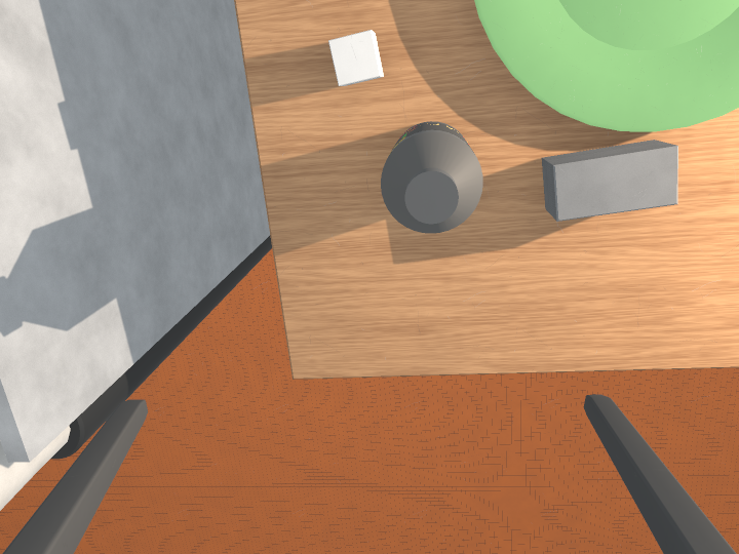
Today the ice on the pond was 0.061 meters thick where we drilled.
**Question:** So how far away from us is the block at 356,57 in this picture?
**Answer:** roughly 0.39 meters

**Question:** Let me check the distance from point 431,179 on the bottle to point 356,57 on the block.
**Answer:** roughly 0.144 meters

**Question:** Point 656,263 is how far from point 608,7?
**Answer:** roughly 0.203 meters

